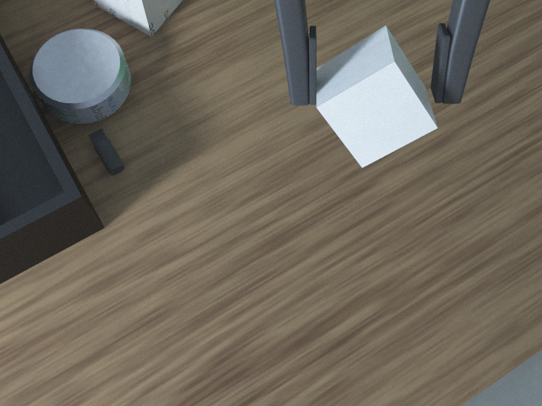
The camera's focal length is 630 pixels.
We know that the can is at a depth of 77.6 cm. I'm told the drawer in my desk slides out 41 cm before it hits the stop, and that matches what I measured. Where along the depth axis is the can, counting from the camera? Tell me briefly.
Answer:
From what you told me, 77.6 cm.
